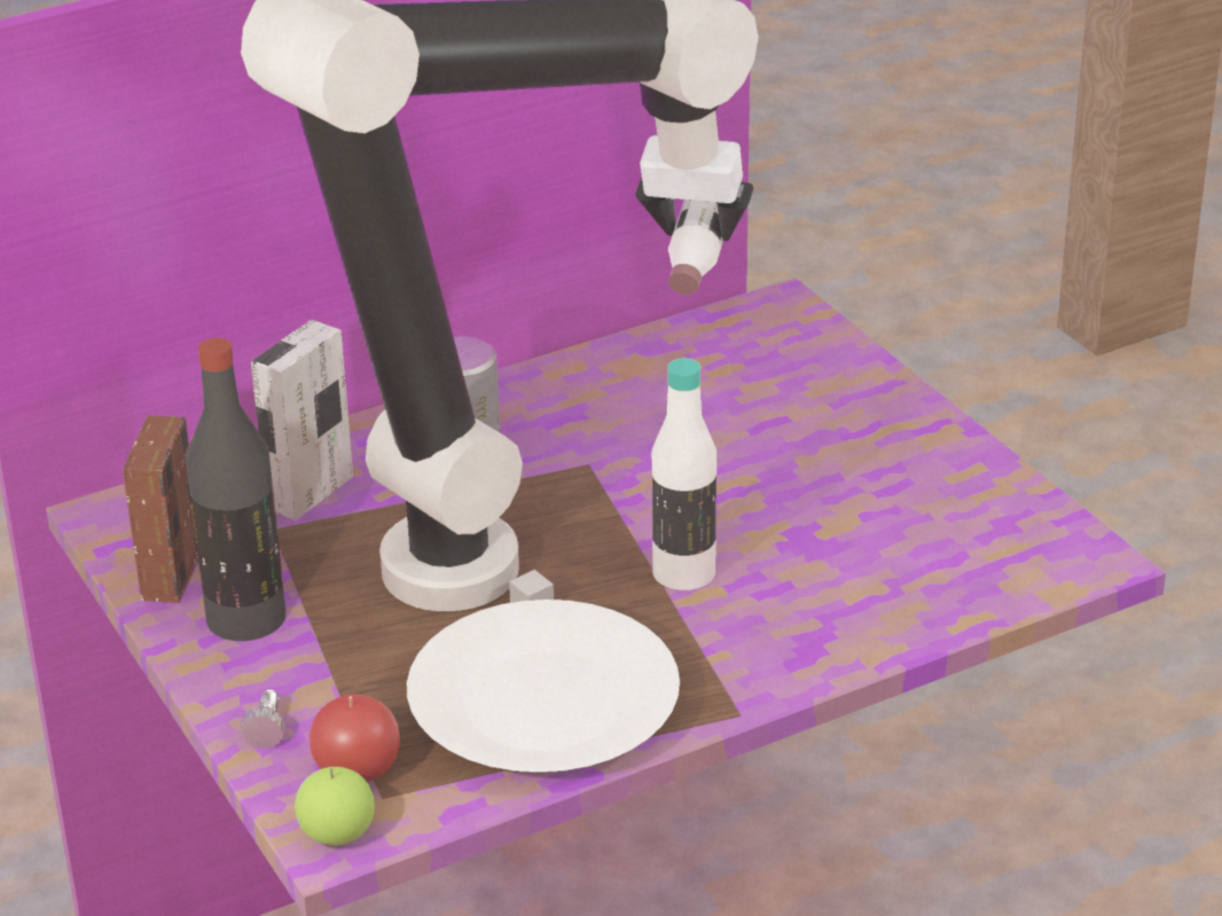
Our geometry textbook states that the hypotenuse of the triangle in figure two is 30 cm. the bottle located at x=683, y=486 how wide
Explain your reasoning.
Depth: about 246.0 cm
Endpoints: (652, 474), (715, 474)
Size in pixels = 715 - 652 = 63 px
Focal length: about 2650 px
Actual size = depth * size in pixels / focal length = 246.0 * 63 / 2650 = 5.8 cm
